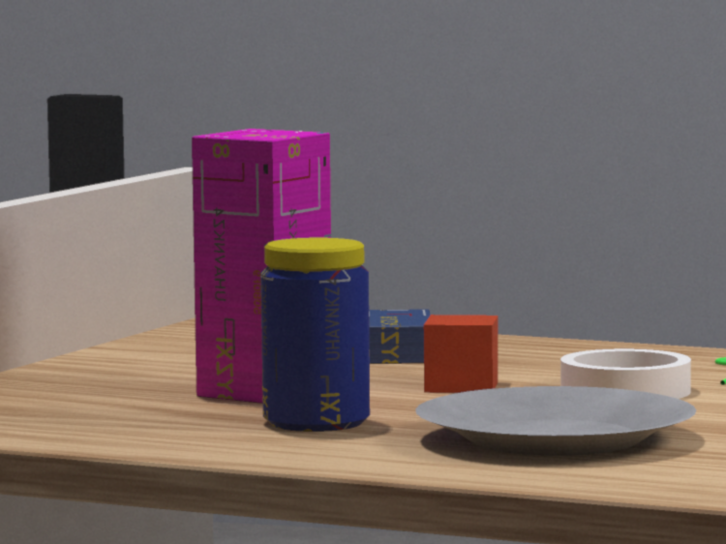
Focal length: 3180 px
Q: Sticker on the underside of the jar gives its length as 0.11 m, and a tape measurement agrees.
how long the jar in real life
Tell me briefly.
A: 0.11 m end to end.
